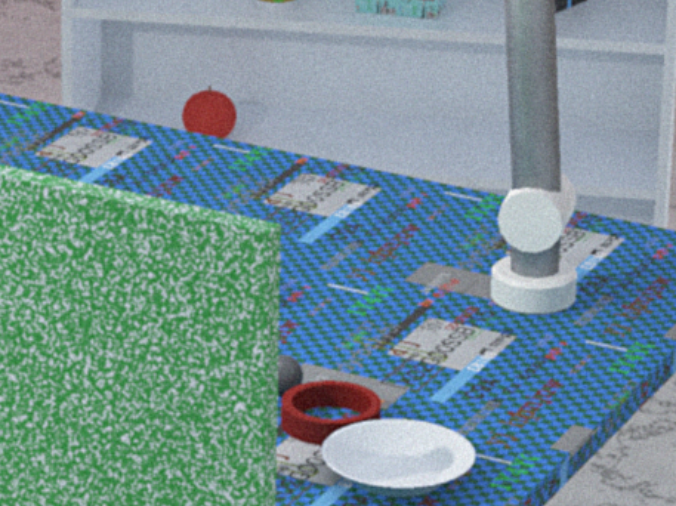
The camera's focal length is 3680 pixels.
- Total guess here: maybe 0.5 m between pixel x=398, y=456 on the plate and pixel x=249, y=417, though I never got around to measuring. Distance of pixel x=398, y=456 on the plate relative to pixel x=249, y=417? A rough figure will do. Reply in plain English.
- A straight line from pixel x=398, y=456 on the plate to pixel x=249, y=417 would be 0.7 m long.
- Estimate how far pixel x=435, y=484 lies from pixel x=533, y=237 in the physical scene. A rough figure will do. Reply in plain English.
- The 3D distance between pixel x=533, y=237 and pixel x=435, y=484 comes to 0.5 m.
